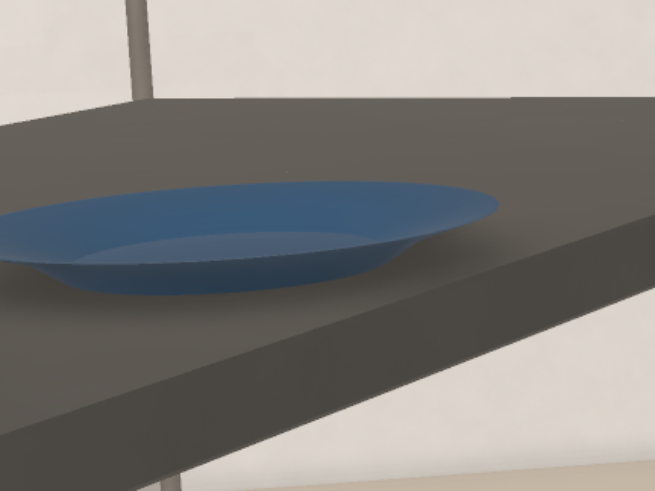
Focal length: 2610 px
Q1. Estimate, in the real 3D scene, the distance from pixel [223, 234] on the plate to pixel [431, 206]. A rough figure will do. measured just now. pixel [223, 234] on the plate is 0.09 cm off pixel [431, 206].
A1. I think there's been a mix-up: it looks like 0.09 m, not 0.09 cm.

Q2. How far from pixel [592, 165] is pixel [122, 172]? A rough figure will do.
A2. approximately 0.25 m

